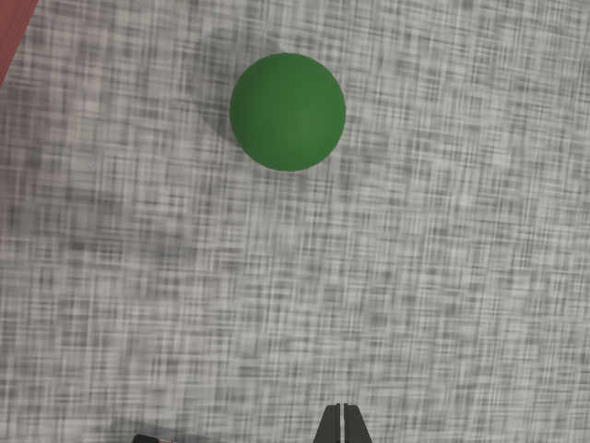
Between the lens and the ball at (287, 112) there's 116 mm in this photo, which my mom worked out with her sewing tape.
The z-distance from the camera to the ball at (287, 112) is 116 mm.
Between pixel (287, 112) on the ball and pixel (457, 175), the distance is 67 mm.
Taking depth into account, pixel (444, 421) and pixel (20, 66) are 160 mm apart.
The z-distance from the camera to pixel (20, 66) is 132 mm.
